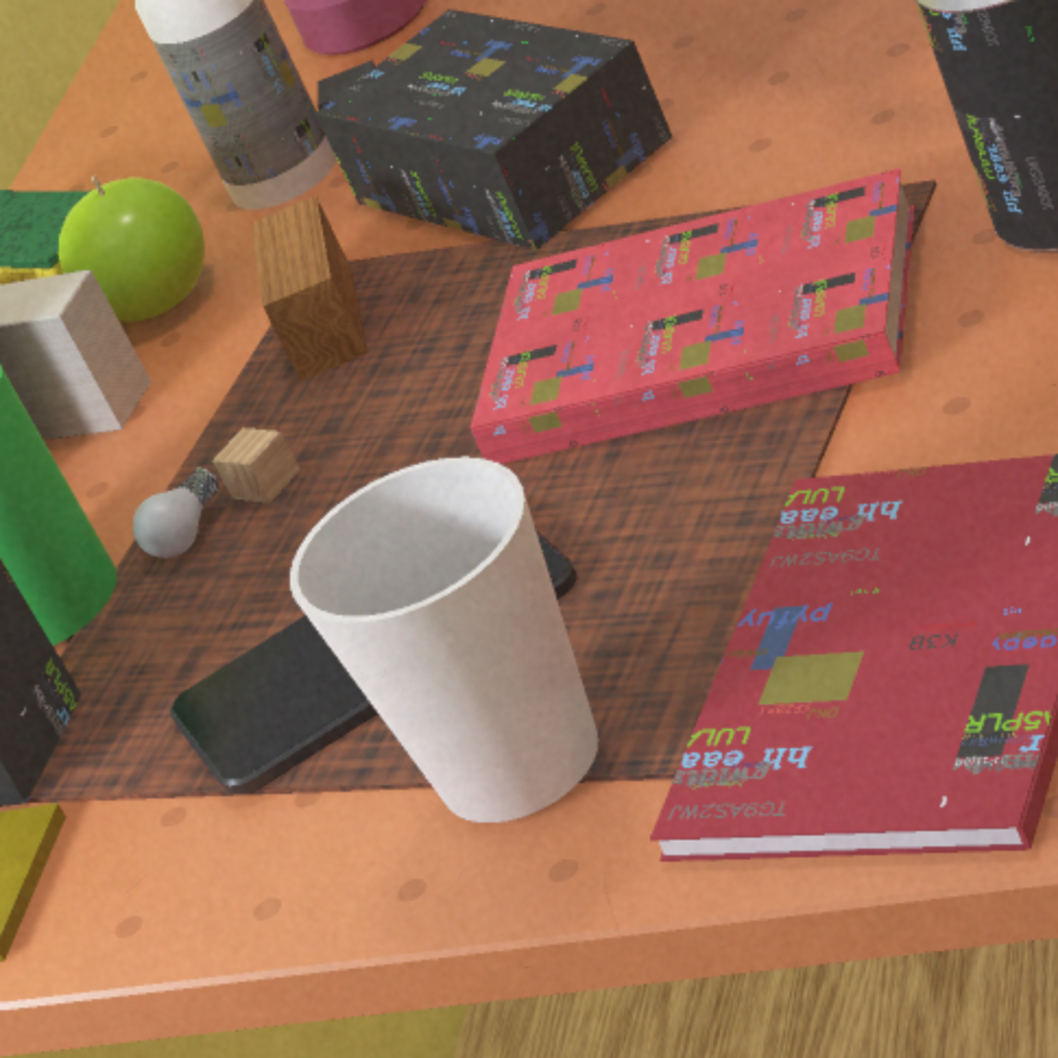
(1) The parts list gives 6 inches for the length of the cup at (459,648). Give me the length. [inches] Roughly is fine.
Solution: No need to estimate: it's 6 inches.
